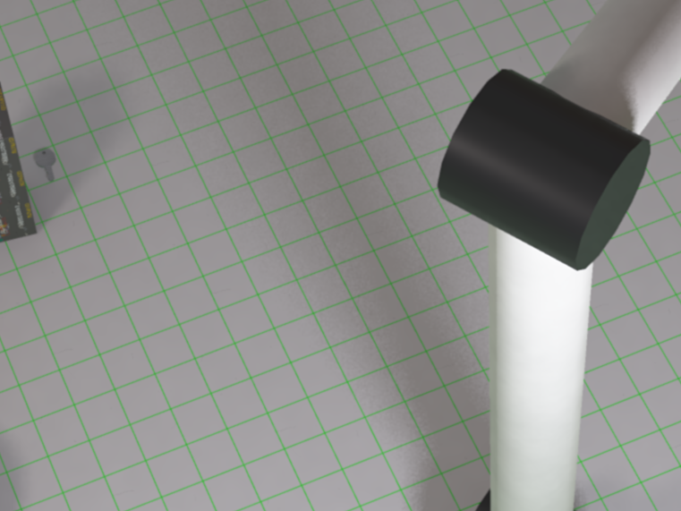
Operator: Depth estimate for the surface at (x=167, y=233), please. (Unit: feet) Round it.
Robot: 8
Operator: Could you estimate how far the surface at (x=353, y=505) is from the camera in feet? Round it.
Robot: 8
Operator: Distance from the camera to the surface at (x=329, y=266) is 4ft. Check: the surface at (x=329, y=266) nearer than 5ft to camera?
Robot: yes
